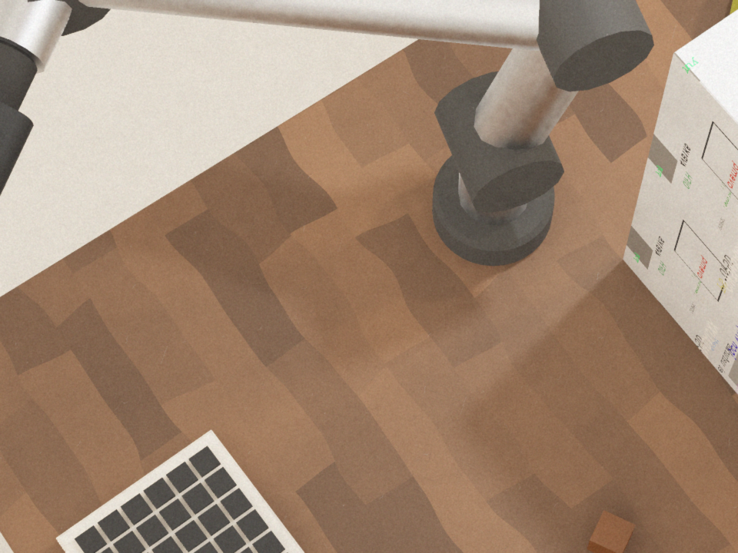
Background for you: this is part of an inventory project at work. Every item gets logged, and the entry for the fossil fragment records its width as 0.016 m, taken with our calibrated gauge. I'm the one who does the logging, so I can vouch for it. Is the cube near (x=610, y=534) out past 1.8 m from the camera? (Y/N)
N

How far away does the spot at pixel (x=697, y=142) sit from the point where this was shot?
It's roughly 1.31 m from the lens.

